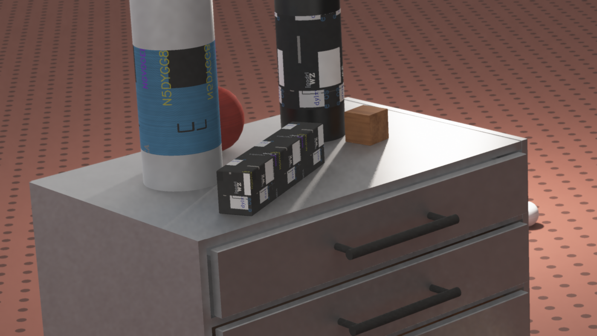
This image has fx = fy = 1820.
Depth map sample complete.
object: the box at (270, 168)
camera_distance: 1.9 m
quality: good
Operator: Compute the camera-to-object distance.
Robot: 1.9 m
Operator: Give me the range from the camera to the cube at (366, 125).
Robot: roughly 2.09 m
